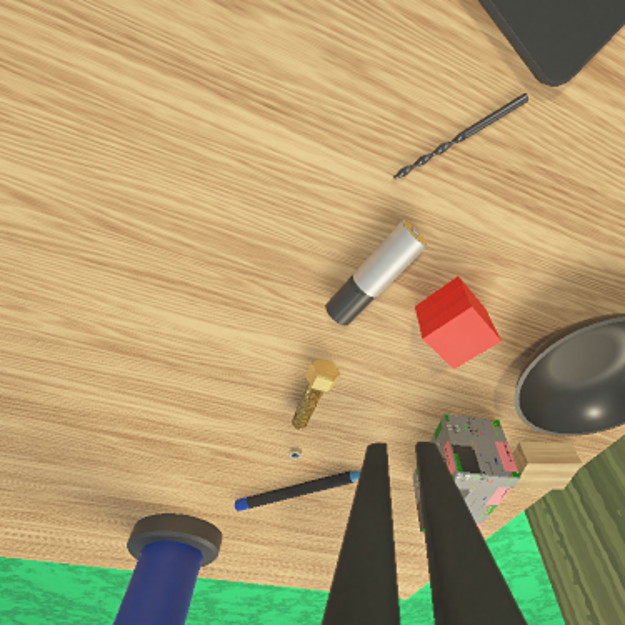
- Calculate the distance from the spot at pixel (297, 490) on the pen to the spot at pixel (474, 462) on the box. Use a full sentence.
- The straight-line distance between the spot at pixel (297, 490) on the pen and the spot at pixel (474, 462) on the box is 167 millimeters.
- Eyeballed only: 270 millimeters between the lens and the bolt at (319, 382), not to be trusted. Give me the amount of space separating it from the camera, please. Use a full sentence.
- The distance from the camera to the bolt at (319, 382) is 246 millimeters.
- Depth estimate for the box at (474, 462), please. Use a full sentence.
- The distance from the camera to the box at (474, 462) is 249 millimeters.
